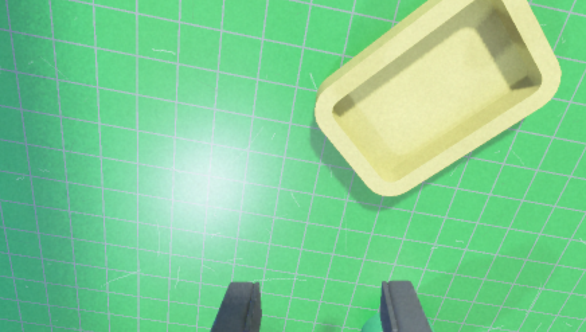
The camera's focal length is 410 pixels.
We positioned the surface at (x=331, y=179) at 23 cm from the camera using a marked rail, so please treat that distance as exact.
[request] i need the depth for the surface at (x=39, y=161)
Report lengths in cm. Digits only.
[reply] 23.9
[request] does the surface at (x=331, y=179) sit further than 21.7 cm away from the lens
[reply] yep
